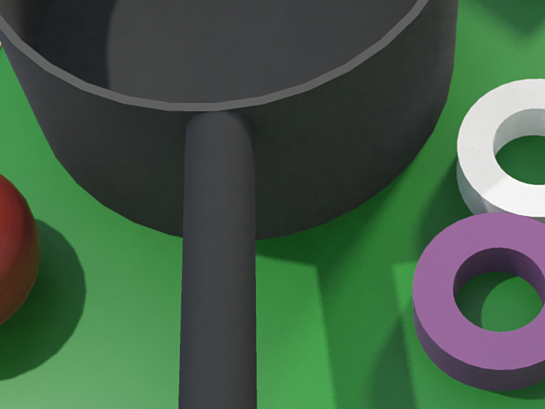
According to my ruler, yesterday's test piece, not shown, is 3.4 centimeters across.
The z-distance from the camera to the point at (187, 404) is 44.5 centimeters.
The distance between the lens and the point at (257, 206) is 57 centimeters.
